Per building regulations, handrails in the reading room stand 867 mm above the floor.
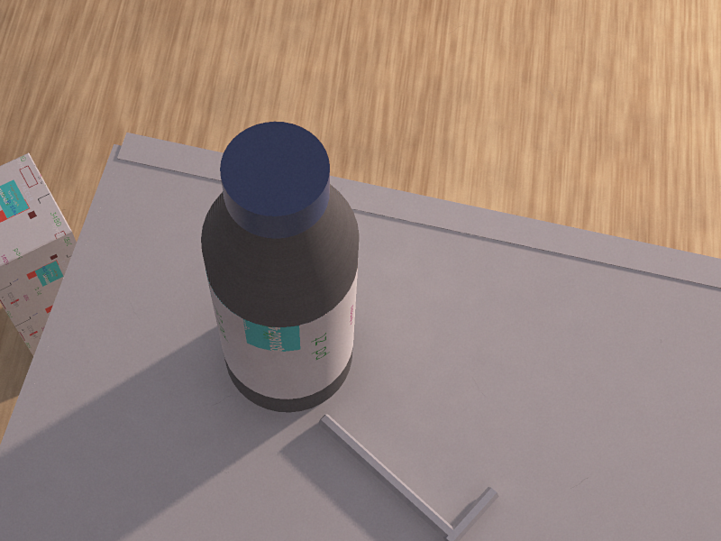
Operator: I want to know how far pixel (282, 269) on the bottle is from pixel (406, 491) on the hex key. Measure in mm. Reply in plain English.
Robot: My estimate is 119 mm.
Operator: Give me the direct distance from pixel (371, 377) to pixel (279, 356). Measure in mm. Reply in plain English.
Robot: It comes to 66 mm.
